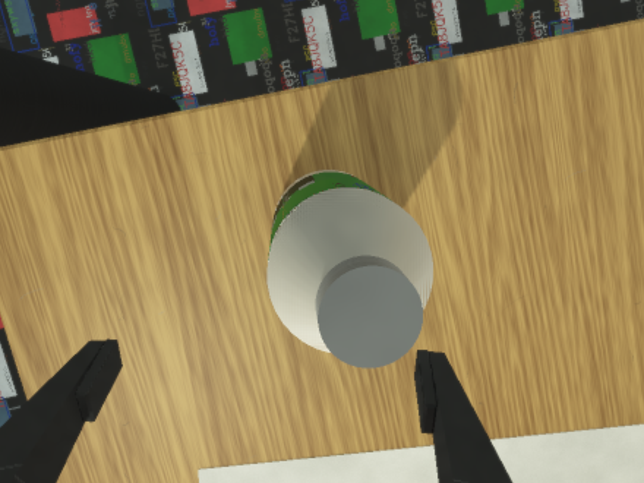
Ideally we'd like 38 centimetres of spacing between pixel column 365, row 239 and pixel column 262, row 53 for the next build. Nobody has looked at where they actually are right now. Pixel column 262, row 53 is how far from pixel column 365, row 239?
around 102 centimetres
